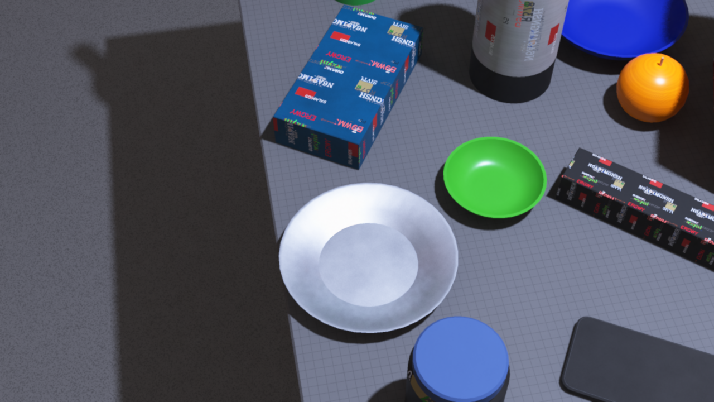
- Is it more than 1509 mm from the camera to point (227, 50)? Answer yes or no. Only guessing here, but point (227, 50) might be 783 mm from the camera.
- yes
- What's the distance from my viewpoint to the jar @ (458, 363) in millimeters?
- 719 mm
